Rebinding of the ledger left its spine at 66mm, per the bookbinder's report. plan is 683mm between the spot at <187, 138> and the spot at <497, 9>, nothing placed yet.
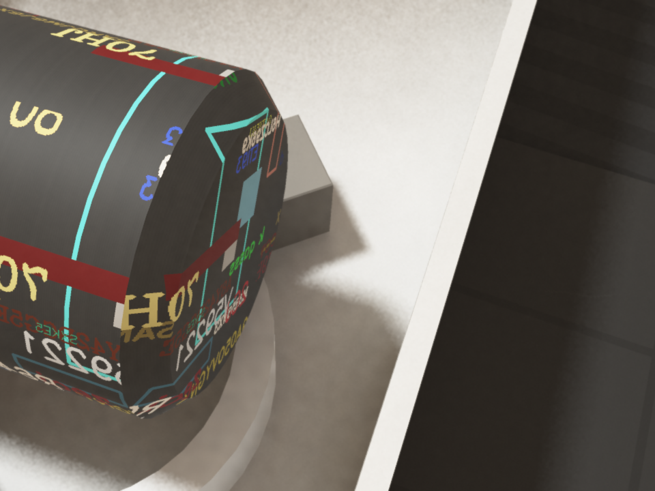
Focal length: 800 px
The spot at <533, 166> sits 247mm from the camera.
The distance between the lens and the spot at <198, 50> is 260mm.
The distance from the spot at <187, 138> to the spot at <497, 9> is 178mm.
